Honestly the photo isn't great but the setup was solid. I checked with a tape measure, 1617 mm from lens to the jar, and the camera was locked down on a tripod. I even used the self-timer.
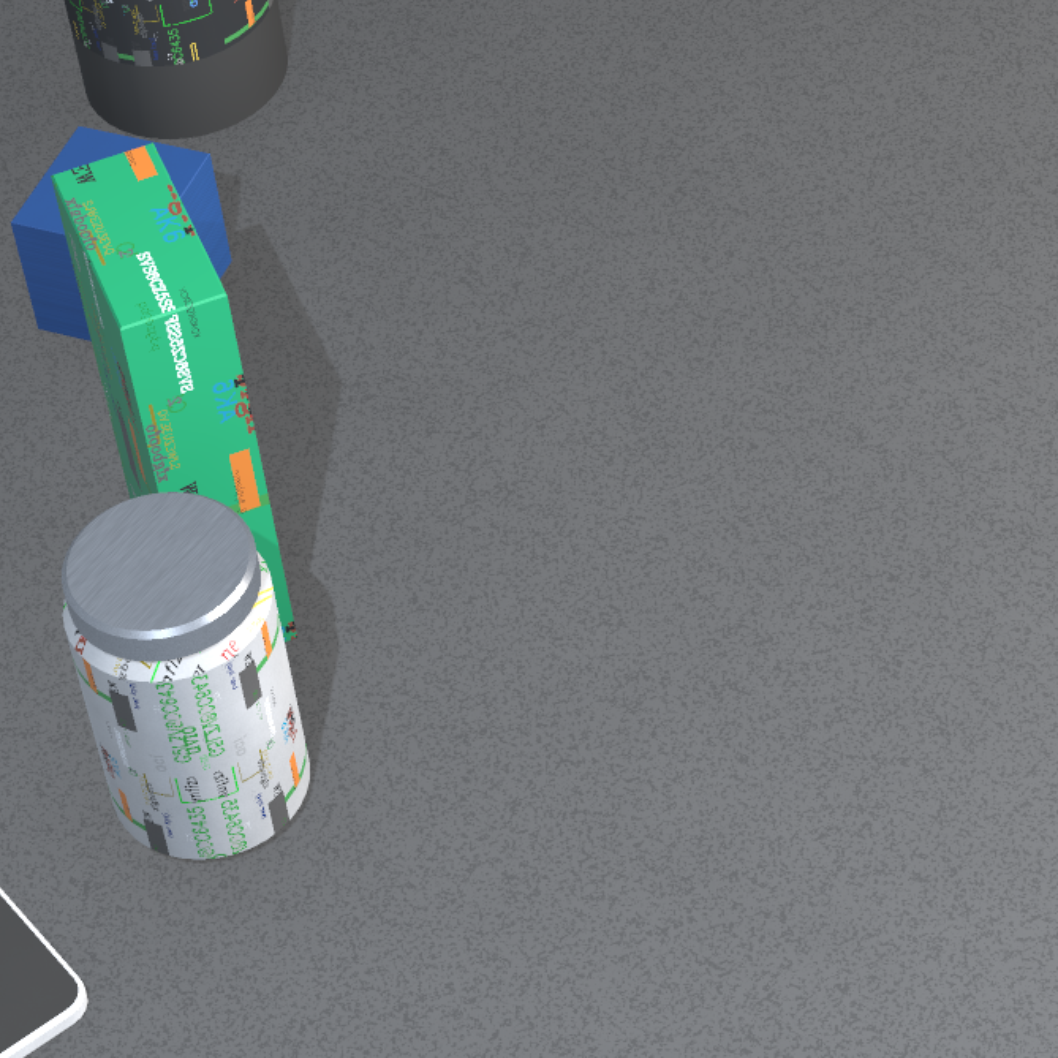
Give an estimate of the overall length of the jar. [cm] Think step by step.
Distance = 161.7 cm (as stated)
Edge pixels: (143, 495), (224, 856)
Size in pixels = √((224 − 143)² + (856 − 495)²) = 370 px
Focal length ≈ 3590 px
Real size = distance × size in pixels ÷ focal length = 161.7 × 370 ÷ 3590 = 16.7 cm
